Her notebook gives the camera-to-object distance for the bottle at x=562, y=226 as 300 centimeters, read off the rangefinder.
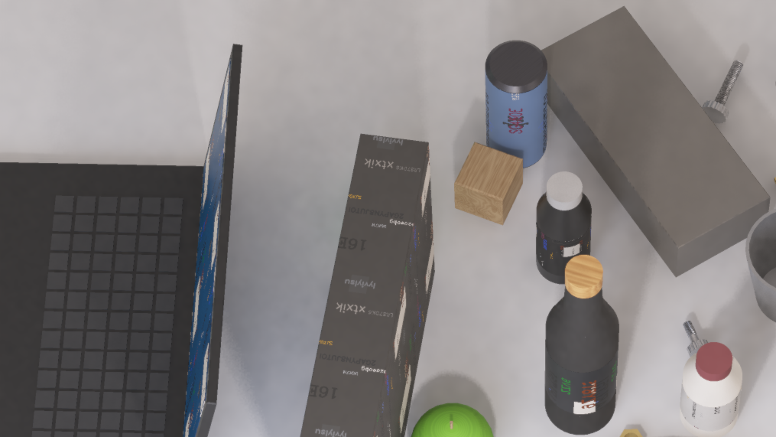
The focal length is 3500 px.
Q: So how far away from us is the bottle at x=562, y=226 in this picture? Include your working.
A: Distance = 300.0 cm (your figure)
So the depth is 300.0 cm.
